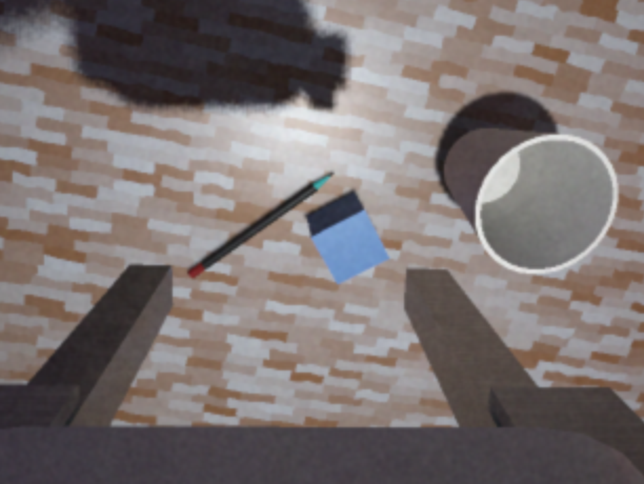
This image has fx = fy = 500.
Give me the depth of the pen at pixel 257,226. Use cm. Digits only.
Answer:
39.4
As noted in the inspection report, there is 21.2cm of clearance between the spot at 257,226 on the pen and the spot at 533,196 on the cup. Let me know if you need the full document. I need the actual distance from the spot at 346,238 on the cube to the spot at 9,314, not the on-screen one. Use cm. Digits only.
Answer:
28
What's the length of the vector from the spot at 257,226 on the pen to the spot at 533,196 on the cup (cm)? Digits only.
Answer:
21.2
